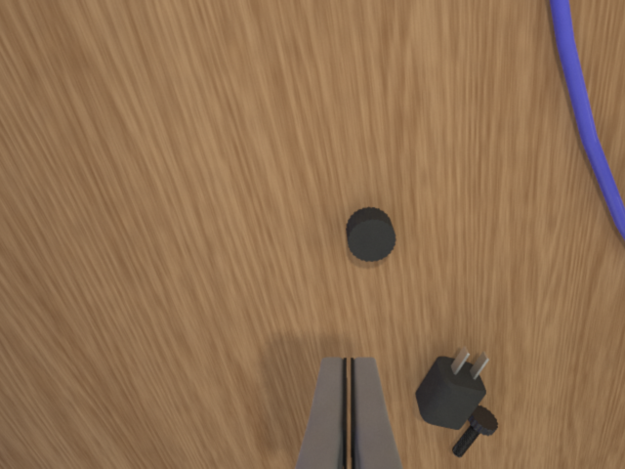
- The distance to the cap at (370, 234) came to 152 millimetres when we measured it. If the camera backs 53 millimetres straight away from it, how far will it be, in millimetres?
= 205
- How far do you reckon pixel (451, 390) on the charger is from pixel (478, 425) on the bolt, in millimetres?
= 38
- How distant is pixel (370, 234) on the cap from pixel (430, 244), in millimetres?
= 29
